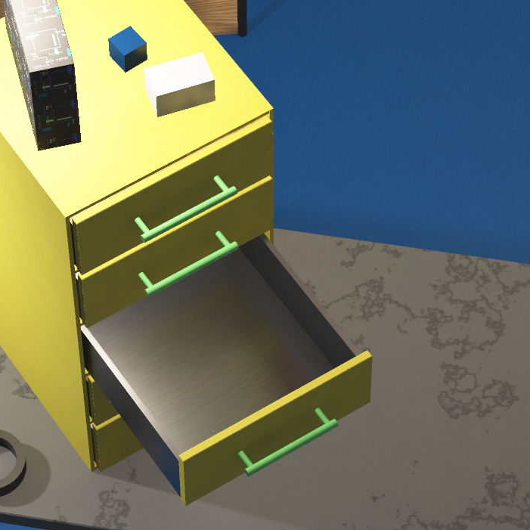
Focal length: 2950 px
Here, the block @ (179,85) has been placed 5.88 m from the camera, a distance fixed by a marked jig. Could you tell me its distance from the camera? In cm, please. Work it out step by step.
Depth = 588.0 cm (your figure)
Answer: 588.0 cm
